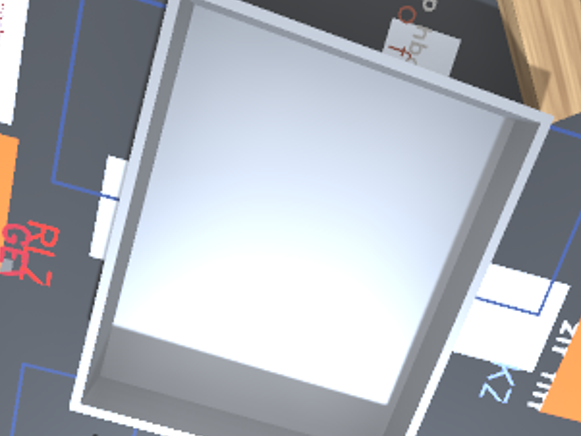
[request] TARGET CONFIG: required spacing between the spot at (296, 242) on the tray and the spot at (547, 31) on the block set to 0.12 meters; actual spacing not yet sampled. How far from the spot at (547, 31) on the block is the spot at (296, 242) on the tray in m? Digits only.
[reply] 0.119
